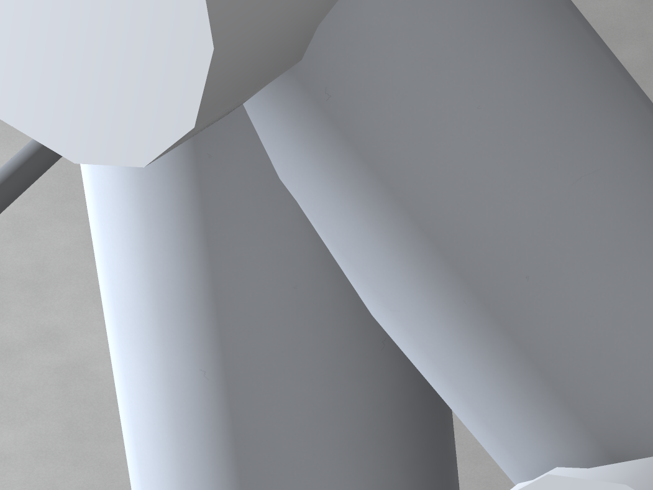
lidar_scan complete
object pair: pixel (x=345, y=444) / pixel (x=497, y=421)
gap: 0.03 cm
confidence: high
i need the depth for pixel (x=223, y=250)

80.3 cm

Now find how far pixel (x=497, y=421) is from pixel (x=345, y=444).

Roughly 4.4 cm. The 0.03 cm figure must have the wrong number or unit.

